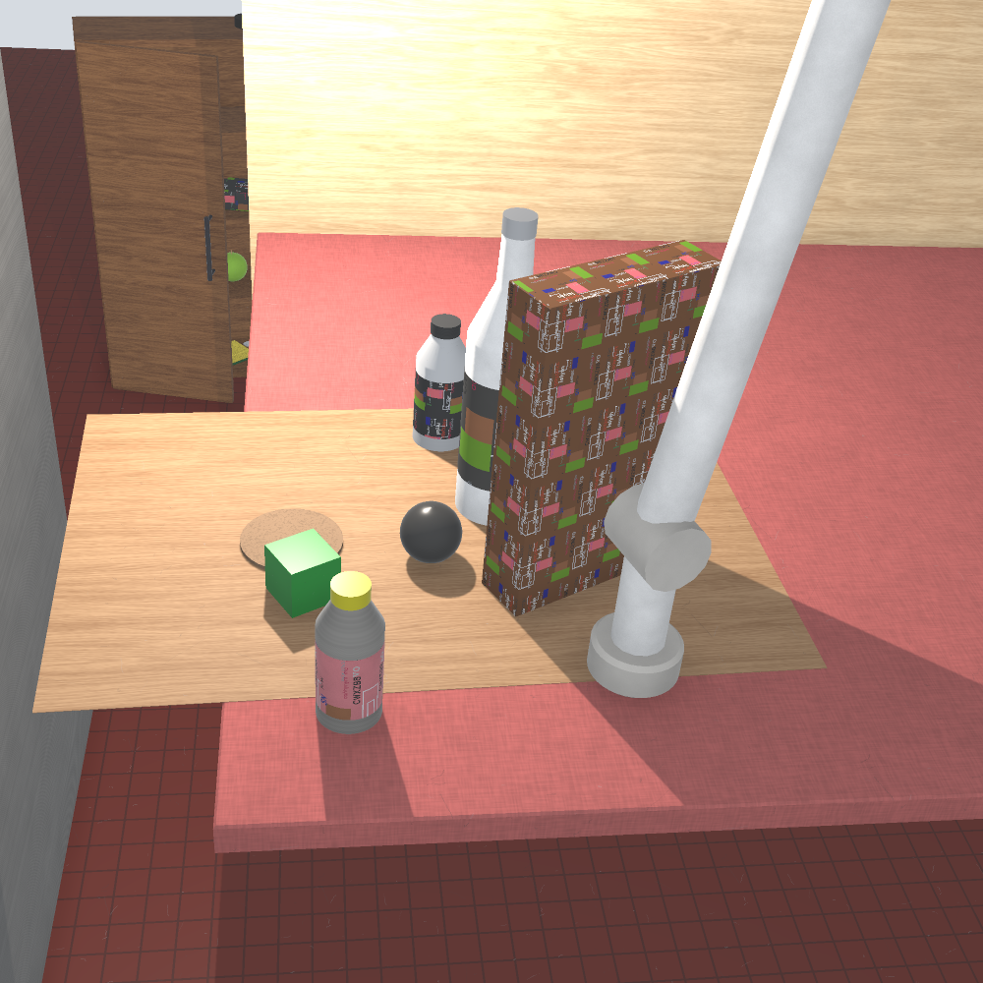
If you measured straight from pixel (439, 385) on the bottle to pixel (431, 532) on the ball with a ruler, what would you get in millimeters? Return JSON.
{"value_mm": 203}
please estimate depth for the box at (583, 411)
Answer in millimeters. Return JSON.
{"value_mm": 1027}
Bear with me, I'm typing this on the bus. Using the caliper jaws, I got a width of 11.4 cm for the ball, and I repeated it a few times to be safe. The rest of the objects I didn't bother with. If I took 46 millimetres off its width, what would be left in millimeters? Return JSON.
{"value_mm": 68}
